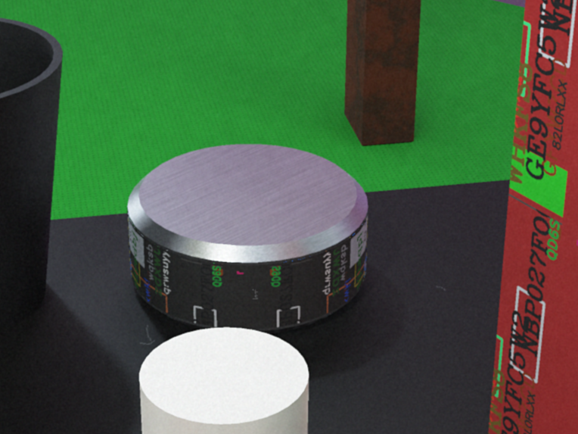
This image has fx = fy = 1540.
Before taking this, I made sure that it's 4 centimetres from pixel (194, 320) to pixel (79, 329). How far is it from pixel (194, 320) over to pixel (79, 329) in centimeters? 4 centimetres
